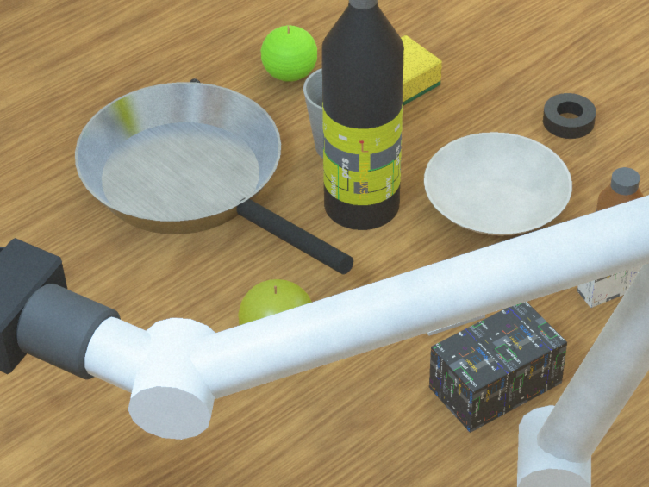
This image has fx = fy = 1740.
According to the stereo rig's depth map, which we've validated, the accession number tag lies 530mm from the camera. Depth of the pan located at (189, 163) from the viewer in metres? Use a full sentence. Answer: The distance from the camera to the pan located at (189, 163) is 2.06 m.
